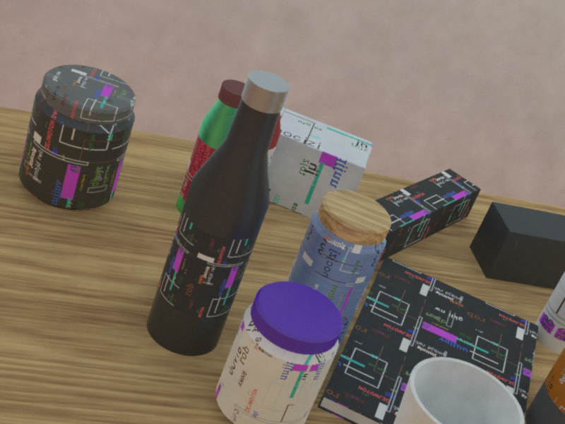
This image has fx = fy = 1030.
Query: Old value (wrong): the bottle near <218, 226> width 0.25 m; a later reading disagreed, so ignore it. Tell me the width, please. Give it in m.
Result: 0.058 m
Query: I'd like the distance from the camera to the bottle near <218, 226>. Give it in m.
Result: 0.747 m
